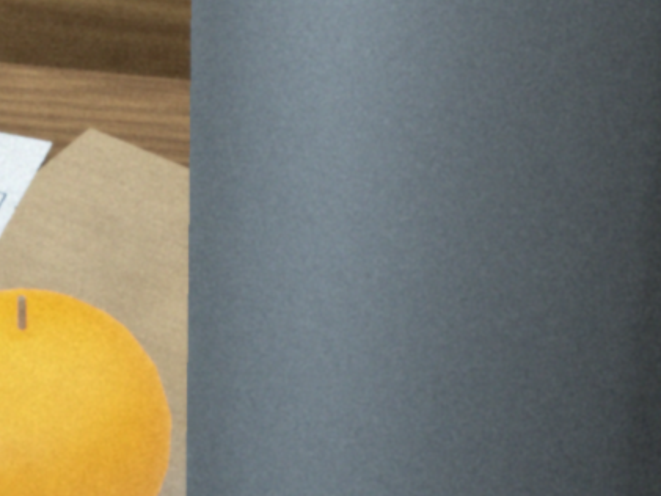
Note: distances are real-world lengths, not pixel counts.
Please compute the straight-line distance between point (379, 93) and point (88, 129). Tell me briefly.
roughly 89 centimeters
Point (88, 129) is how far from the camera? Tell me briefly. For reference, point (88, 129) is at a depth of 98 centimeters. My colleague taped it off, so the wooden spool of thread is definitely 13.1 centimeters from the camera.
From what you told me, 98 centimeters.
